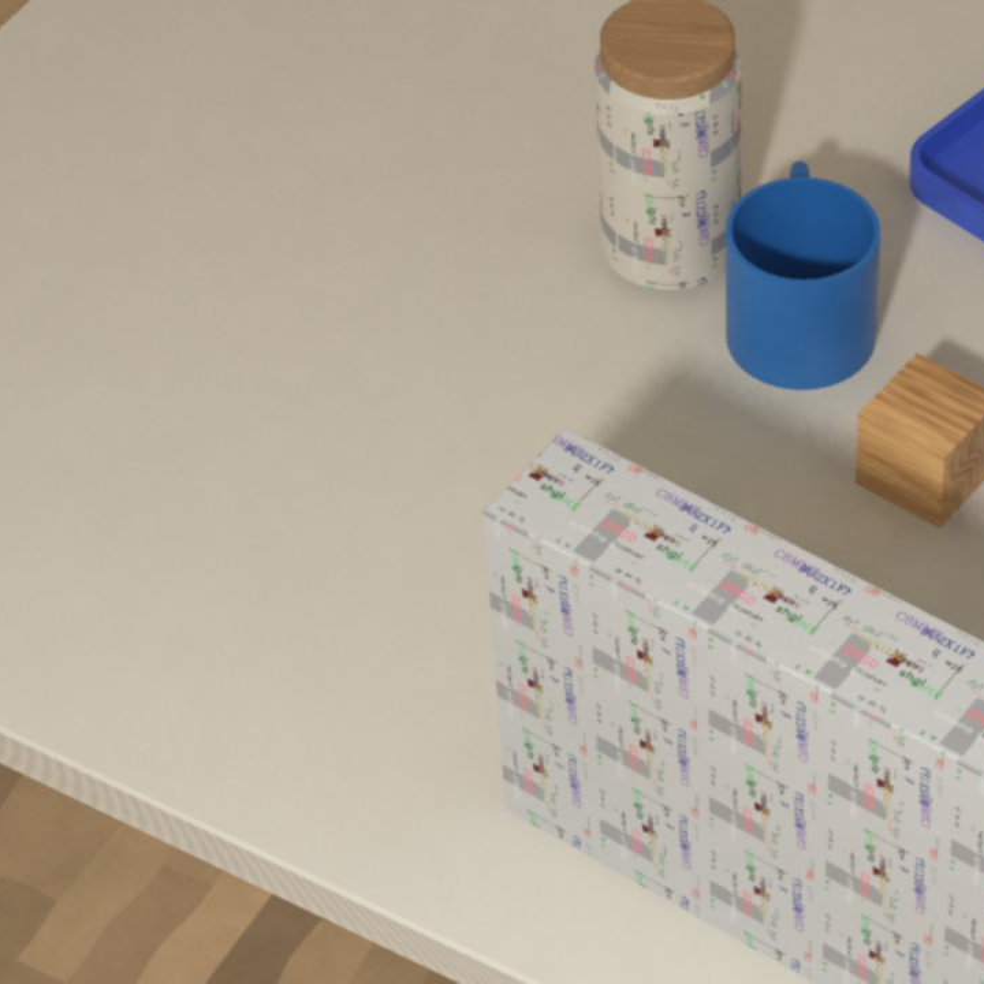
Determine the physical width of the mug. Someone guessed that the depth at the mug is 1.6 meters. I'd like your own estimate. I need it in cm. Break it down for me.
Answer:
Depth ≈ 187.8 cm
Opposite edges: (726, 275), (878, 275)
Apparent span = 878 - 726 = 152 px
Focal length ≈ 3710 px
Actual span = depth · apparent span / focal length = 187.8 · 152 / 3710 = 7.7 cm
